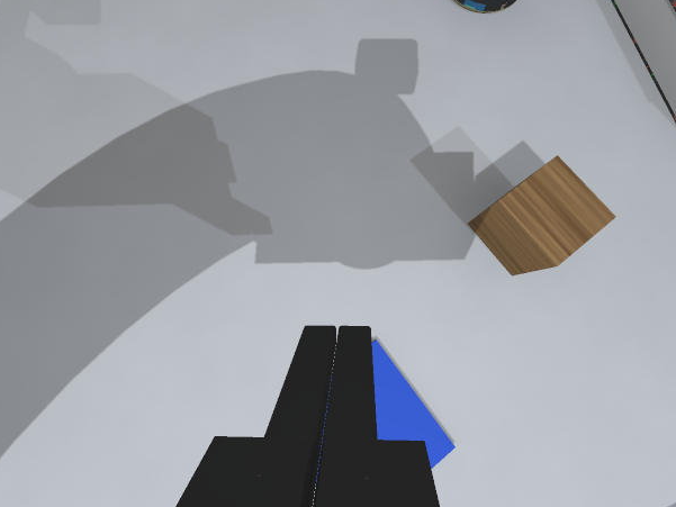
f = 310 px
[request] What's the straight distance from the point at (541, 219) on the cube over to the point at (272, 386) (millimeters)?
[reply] 185 mm
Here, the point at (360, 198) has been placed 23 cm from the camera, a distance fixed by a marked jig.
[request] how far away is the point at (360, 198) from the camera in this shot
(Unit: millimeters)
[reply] 230 mm
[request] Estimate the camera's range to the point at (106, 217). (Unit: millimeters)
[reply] 233 mm
